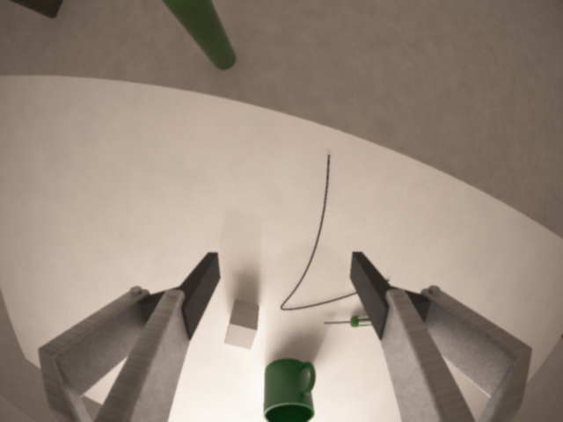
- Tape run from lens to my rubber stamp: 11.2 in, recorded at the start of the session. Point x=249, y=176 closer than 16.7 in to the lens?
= yes
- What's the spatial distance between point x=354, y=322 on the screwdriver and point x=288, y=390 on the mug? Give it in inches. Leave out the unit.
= 5.8
